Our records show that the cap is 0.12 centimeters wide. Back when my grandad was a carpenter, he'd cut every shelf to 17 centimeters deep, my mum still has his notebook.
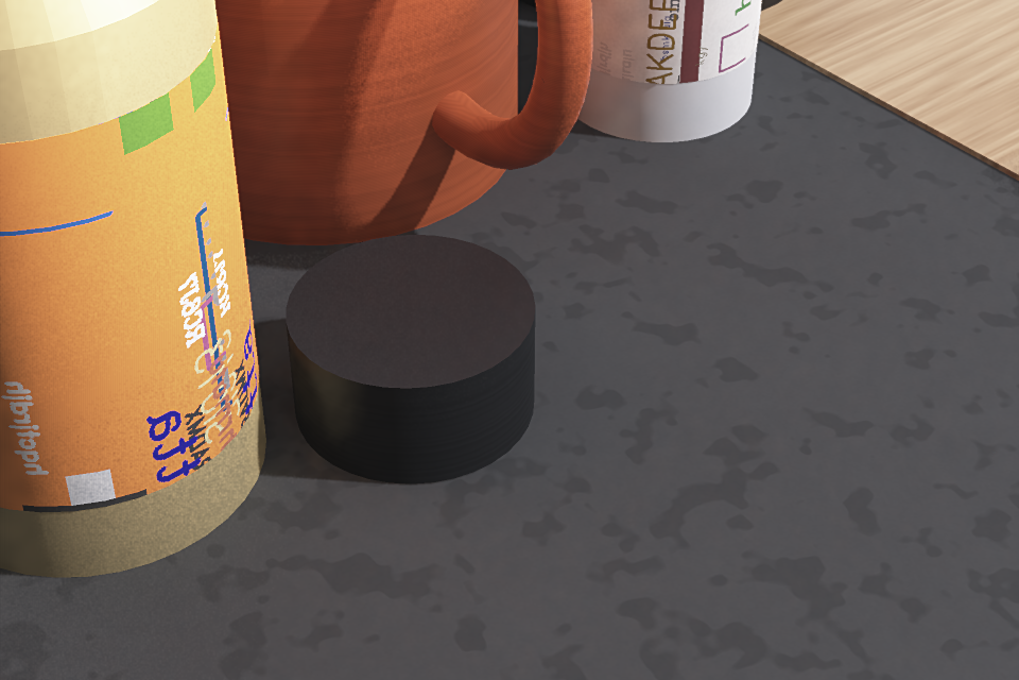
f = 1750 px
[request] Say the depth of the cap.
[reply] approx. 29.7 centimeters
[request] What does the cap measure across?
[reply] It looks closer to 4.2 centimeters, so I'd double-check that 0.12 centimeters.
